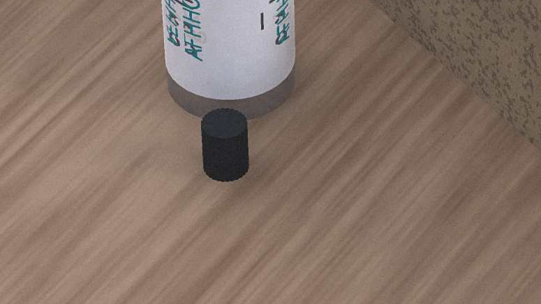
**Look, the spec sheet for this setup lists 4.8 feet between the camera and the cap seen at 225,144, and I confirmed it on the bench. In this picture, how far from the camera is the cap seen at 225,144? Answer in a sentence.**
It's 4.8 feet, as stated.

